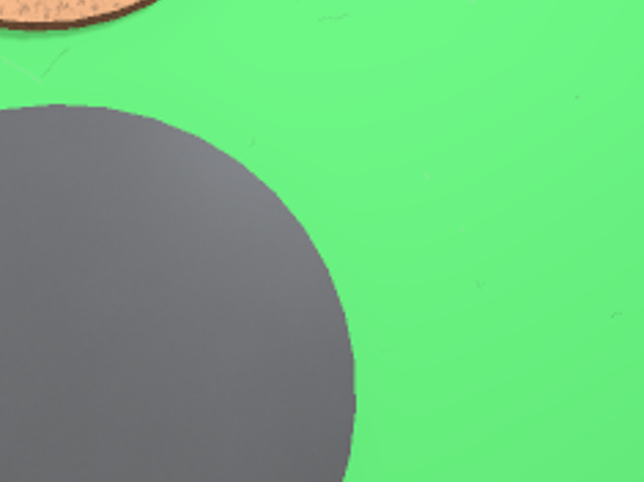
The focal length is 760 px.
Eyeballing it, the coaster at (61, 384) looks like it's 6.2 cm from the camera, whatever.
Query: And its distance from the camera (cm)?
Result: 12.8
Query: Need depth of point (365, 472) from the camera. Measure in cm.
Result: 14.6
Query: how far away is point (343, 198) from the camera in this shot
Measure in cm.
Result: 15.3
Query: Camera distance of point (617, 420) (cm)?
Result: 16.3
